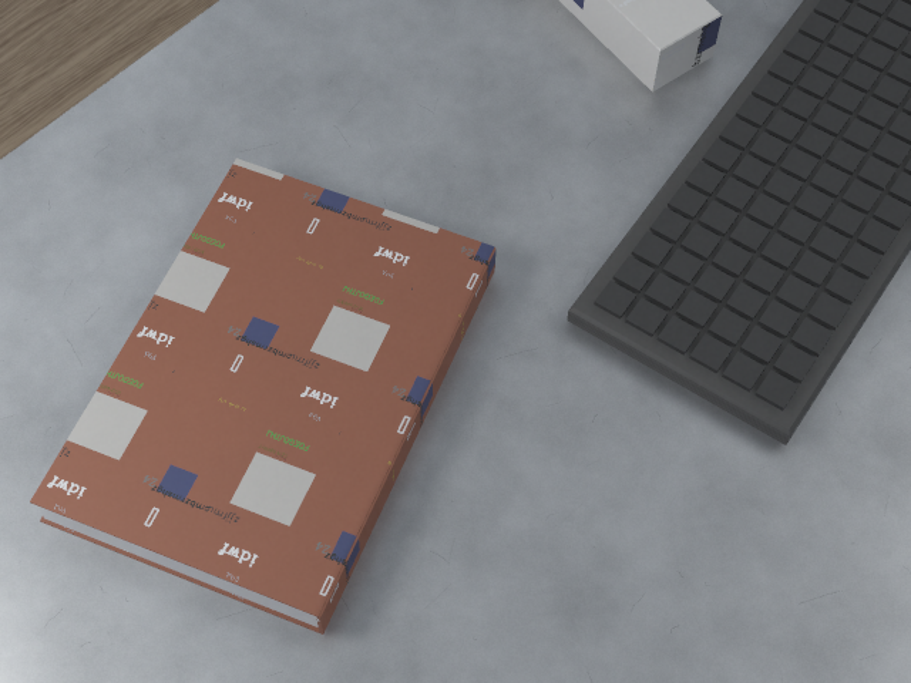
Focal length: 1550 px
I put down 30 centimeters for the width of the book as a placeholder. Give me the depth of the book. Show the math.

Physical size: about 15.4 cm
Opposite edges: (137, 323), (409, 451)
Size in pixels = sqrt((409 - 137)^2 + (451 - 323)^2) = 301 px
Depth = focal length * physical size / size in pixels = 1550 * 15.4 / 301 = 79.3 cm
